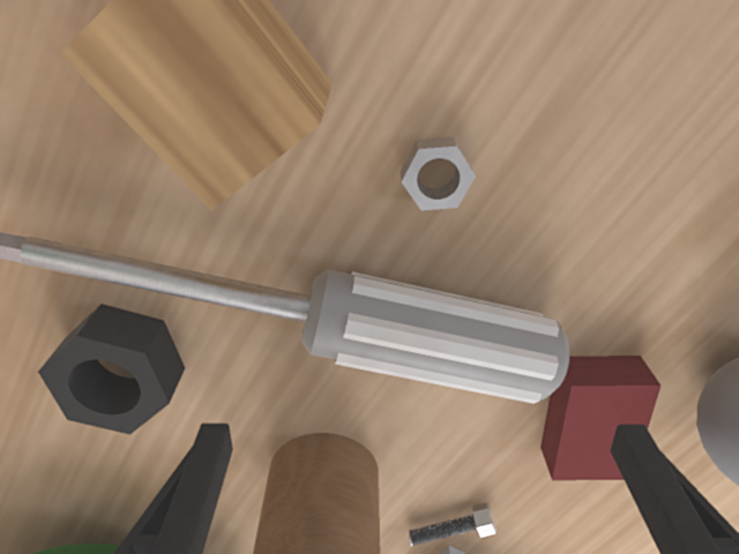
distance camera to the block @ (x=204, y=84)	9.9cm
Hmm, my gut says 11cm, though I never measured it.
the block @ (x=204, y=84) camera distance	9.9cm
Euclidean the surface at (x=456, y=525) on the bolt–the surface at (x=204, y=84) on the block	17.6cm
